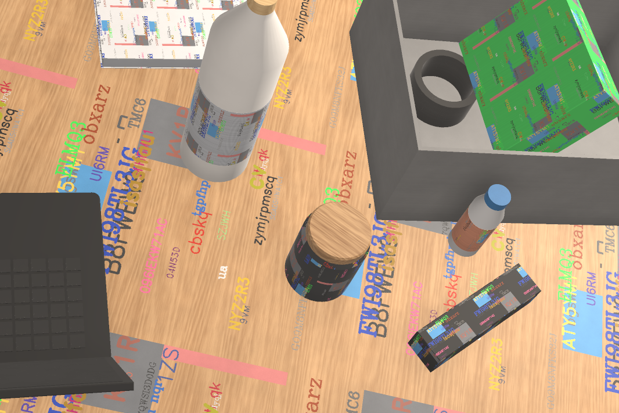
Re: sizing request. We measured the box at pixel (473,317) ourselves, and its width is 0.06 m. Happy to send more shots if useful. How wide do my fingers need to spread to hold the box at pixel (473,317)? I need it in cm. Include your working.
Real span = 6.0 cm (your figure)
There's nothing to calculate: the width is 6.0 cm.
